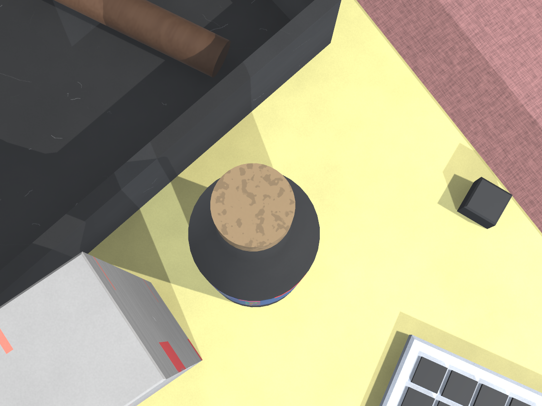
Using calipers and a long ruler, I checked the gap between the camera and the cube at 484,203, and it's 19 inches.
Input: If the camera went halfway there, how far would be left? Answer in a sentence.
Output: Going by the figure you gave, it's 9.5 inches.
